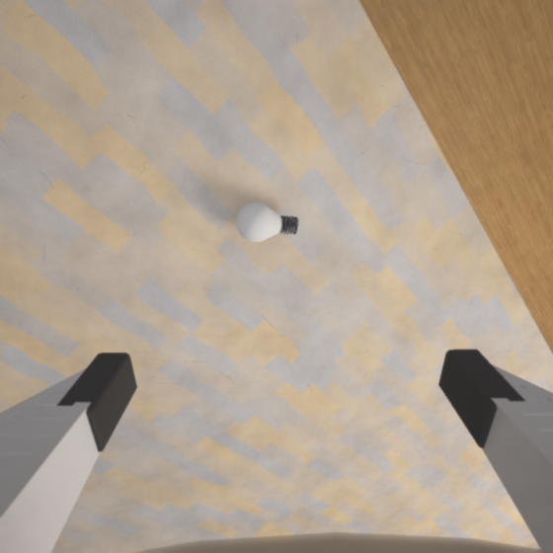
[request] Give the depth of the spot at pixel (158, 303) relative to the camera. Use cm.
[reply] 32.3 centimeters.
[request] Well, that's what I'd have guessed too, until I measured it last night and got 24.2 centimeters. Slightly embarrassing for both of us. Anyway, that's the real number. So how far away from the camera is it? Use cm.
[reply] 24.2 centimeters.
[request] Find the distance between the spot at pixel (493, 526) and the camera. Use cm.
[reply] 49.8 centimeters.
